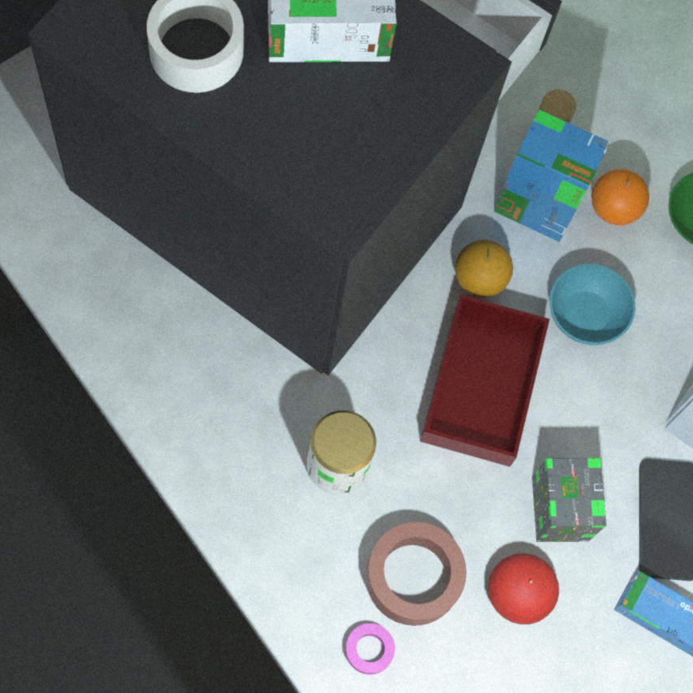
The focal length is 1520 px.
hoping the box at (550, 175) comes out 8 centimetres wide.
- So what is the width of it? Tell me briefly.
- Approximately 9 centimetres.
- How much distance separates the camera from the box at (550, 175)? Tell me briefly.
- 177 centimetres or so.
